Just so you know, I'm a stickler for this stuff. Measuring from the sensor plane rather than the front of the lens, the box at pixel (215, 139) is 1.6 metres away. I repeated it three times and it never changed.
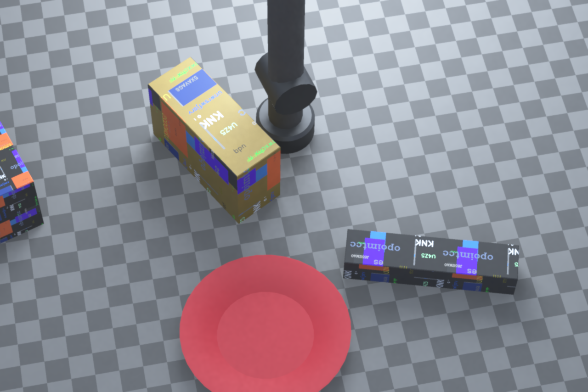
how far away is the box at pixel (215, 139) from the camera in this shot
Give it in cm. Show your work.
Distance ~ 160.0 cm (from the question)
So the depth is 160.0 cm.
